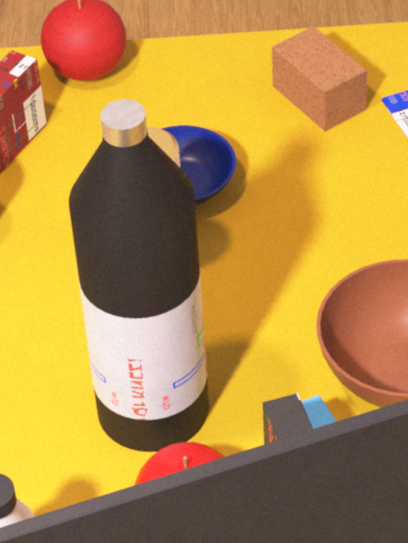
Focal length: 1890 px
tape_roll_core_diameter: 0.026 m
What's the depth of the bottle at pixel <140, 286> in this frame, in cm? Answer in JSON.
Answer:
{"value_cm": 131.7}
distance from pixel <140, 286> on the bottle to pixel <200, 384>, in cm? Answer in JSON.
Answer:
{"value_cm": 14.5}
